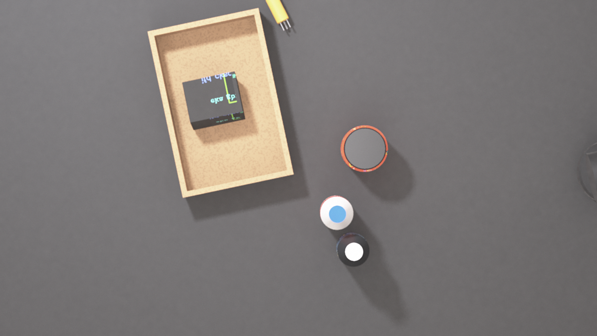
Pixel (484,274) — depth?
4.09 meters

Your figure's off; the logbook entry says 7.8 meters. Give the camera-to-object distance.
7.8 meters

